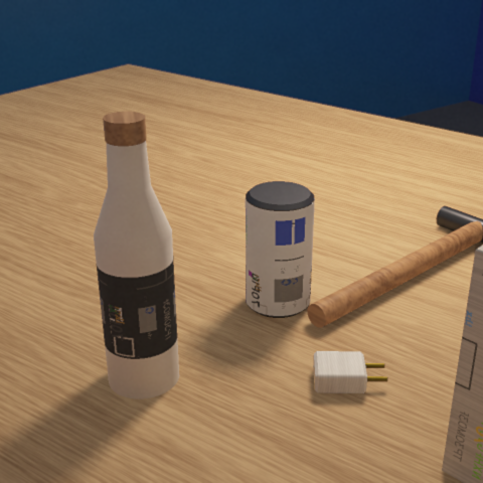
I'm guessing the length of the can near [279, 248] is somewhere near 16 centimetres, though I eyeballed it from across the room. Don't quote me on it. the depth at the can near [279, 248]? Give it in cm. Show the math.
Actual size ≈ 13.2 cm
Opposite edges: (280, 181), (280, 317)
Size in the image = 317 − 181 = 136 px
Focal length ≈ 740 px
Distance from the camera = focal length × actual size / size in the image = 740 × 13.2 / 136 = 71.8 cm
